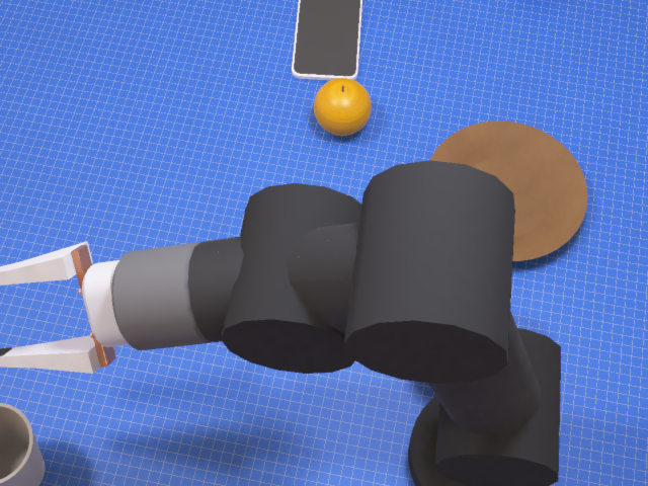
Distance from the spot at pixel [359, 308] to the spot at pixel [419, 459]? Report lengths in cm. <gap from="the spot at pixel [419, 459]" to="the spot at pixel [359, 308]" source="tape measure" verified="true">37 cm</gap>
37 cm.
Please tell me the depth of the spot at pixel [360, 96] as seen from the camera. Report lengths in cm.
Approx. 108.2 cm.
